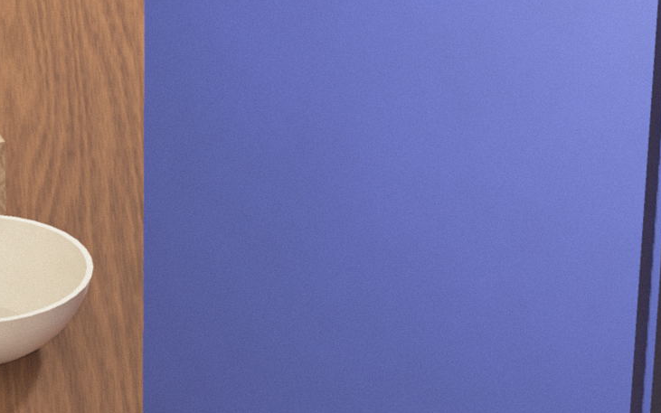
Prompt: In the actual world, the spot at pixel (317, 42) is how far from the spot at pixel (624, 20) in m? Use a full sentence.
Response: Measured point to point, the spot at pixel (317, 42) and the spot at pixel (624, 20) are 0.14 metres apart.

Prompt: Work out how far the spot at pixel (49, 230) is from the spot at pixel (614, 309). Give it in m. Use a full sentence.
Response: A straight line from the spot at pixel (49, 230) to the spot at pixel (614, 309) would be 0.63 metres long.

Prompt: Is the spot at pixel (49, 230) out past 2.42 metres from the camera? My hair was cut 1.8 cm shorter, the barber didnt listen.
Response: Nope.

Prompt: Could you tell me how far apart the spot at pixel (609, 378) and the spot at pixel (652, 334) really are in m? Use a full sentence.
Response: From the spot at pixel (609, 378) to the spot at pixel (652, 334) it is 0.02 metres.

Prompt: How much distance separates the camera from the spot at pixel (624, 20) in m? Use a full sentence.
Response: The camera depth at the spot at pixel (624, 20) is 1.33 metres.

